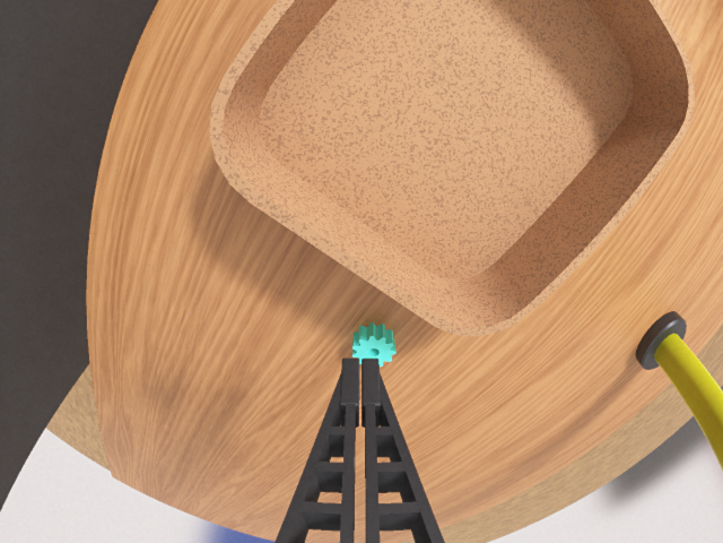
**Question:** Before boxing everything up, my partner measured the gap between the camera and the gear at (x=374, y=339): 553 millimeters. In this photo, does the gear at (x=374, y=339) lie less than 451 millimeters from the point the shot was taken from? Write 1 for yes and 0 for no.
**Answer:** 0

